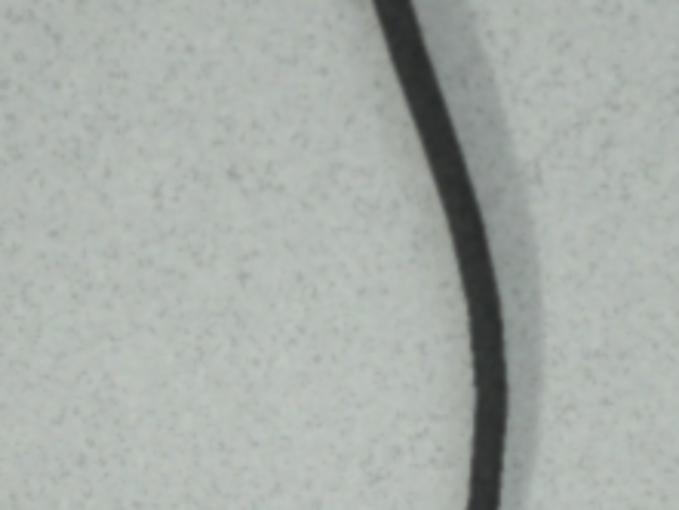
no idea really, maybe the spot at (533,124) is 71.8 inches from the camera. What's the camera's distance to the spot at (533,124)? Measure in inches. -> 5.5
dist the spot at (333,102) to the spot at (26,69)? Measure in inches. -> 1.8
